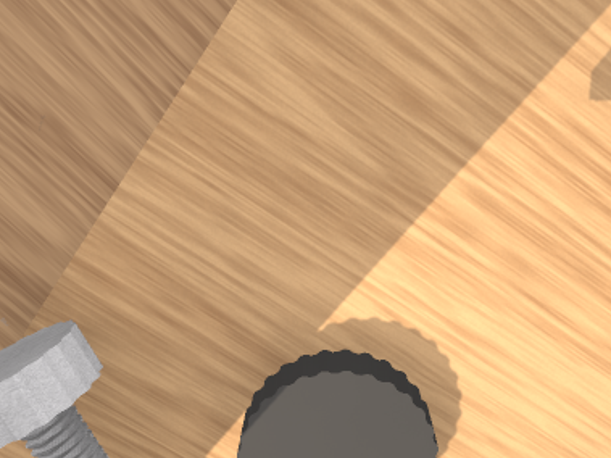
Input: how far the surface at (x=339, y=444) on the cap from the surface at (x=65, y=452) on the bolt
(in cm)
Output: 7.4 centimeters
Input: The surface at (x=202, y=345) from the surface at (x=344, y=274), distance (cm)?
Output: 4.7 centimeters
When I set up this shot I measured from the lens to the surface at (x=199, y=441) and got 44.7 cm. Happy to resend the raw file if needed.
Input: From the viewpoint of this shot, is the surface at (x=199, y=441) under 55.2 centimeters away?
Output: yes
